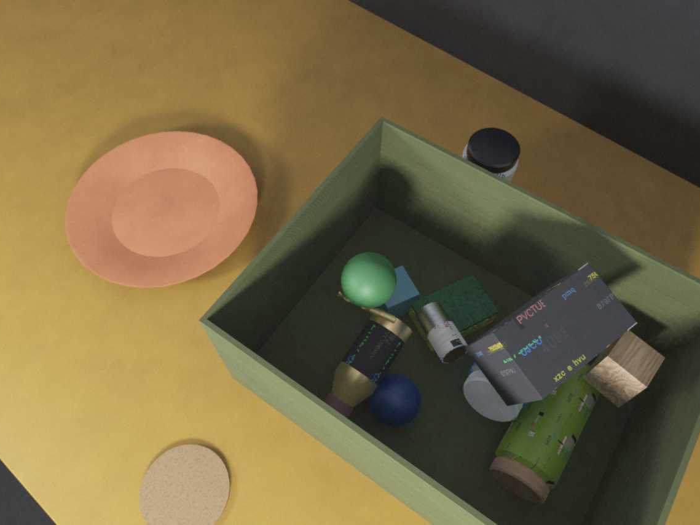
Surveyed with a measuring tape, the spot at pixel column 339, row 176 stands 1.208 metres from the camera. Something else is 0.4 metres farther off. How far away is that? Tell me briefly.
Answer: That comes to 1.608 metres.
